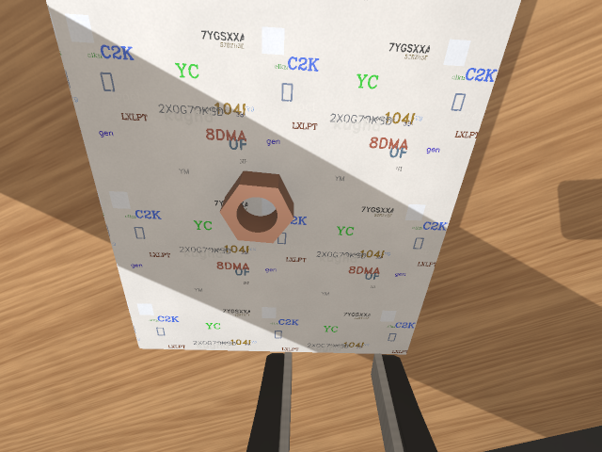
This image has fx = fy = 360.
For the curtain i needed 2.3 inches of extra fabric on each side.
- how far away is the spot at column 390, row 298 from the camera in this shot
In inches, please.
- 7.3 inches
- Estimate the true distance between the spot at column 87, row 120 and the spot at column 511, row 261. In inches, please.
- 8.3 inches
